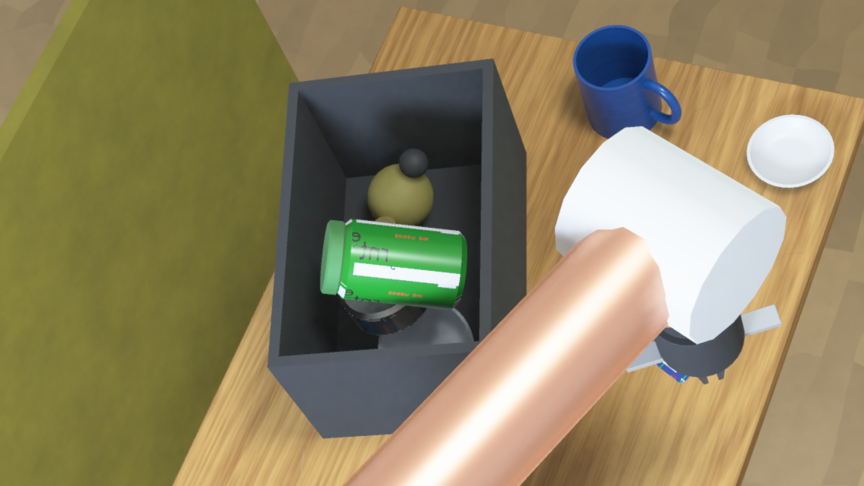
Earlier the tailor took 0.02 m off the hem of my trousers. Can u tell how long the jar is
Approximately 0.13 m
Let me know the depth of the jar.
Approximately 1.45 m
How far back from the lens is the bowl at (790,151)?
Approximately 1.59 m
